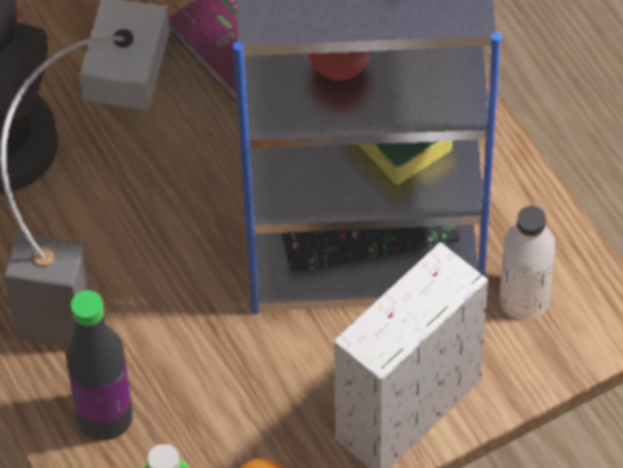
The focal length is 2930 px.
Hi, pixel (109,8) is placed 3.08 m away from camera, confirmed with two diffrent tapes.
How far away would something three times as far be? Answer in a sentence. That comes to 9.24 m.
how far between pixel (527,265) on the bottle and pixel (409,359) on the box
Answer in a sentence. It comes to 0.2 m.
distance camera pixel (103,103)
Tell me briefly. 3.07 m from the camera.
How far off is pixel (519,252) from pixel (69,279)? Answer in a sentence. It comes to 0.44 m.
